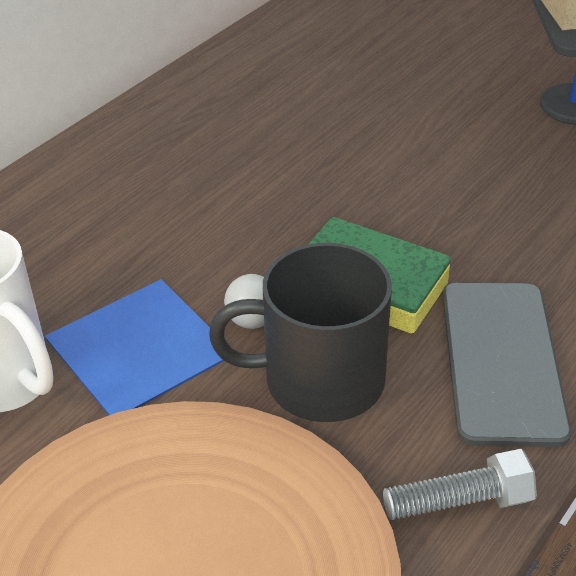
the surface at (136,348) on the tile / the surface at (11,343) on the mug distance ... 0.101 m.
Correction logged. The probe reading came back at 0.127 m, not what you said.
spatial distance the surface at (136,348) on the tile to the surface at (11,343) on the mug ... 0.127 m.
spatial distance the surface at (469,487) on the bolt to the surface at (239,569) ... 0.183 m.
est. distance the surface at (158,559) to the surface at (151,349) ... 0.22 m.
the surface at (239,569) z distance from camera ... 0.751 m.
